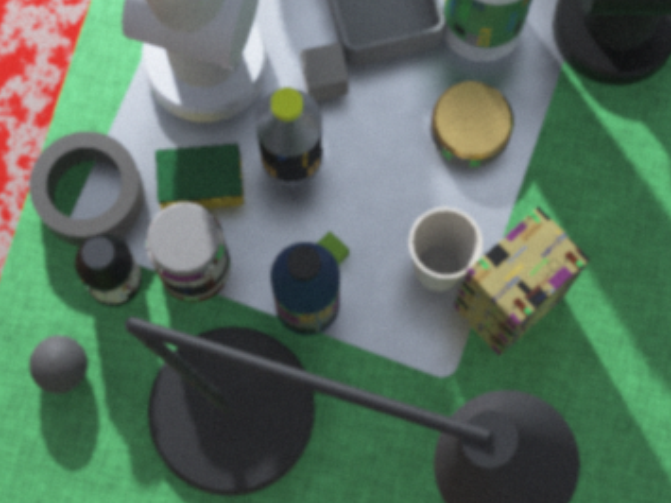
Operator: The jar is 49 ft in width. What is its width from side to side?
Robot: 49 ft can't be right. It looks like about 0.2 ft.
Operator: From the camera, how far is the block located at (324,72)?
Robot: around 5.1 ft
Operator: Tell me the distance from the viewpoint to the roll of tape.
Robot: around 5 ft
